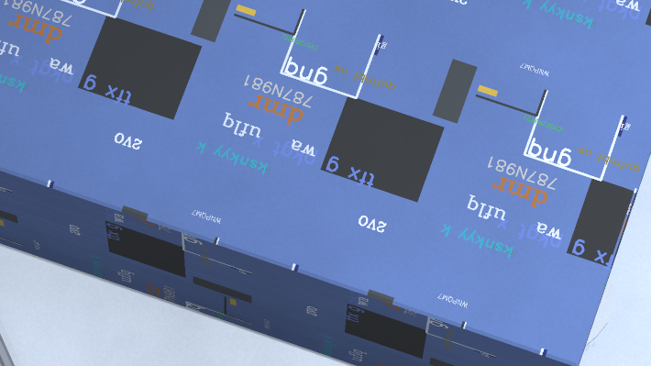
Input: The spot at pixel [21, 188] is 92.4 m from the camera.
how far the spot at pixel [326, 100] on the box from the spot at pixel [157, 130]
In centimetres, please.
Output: Looks like 4.6 centimeters.
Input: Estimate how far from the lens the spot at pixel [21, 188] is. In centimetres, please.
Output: Roughly 92.4 centimeters. The 92.4 m figure must have the wrong number or unit.
